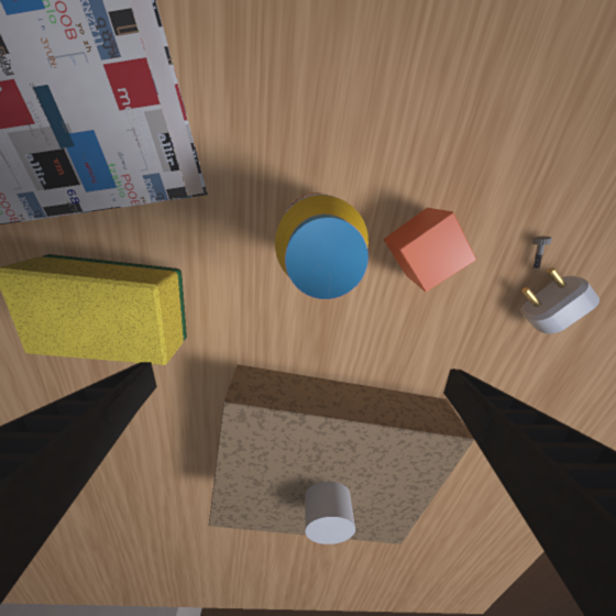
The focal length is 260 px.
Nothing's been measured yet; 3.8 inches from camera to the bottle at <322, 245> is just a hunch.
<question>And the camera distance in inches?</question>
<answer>about 3.6 inches</answer>
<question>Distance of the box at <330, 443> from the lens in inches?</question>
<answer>about 7.8 inches</answer>
